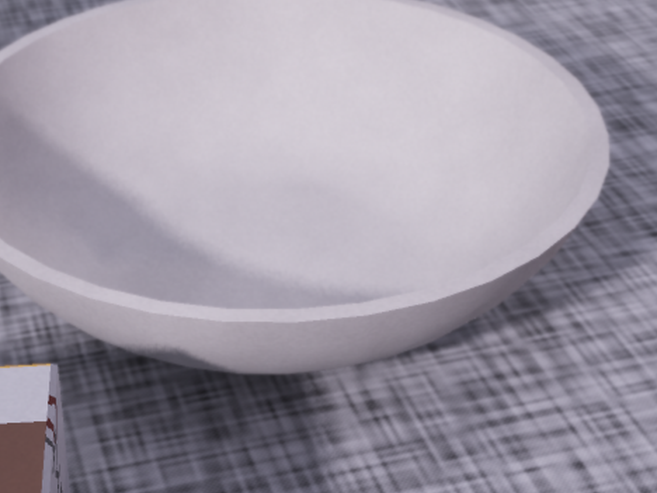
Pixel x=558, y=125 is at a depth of 0.264 metres.
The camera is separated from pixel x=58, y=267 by 0.253 metres.
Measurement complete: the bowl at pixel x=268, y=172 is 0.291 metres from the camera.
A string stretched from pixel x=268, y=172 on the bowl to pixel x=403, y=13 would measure 0.042 metres.
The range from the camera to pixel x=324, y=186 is 0.287 metres.
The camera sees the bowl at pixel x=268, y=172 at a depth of 0.291 metres.
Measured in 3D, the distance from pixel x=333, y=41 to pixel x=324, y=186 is 0.032 metres.
